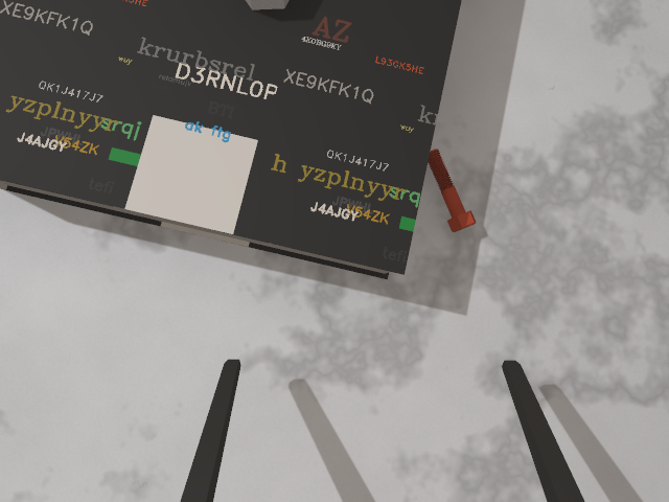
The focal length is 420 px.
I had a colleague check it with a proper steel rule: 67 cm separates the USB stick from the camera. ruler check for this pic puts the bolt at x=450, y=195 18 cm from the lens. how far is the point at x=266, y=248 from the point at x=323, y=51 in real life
8.1 cm
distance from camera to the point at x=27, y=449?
Depth: 16.7 cm.
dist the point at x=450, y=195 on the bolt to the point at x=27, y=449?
It comes to 20.2 cm.
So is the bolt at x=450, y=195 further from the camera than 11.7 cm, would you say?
yes
